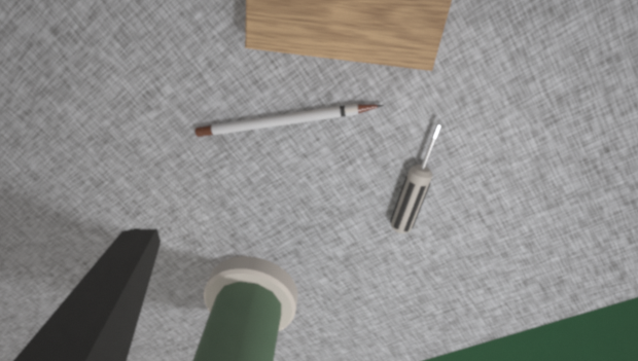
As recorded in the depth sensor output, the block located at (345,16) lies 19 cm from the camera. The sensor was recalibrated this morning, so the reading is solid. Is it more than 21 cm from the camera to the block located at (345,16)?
nope
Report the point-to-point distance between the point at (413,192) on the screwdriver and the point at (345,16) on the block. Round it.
Straight line: 11 cm.
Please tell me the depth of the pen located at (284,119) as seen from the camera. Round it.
23 cm from the camera.
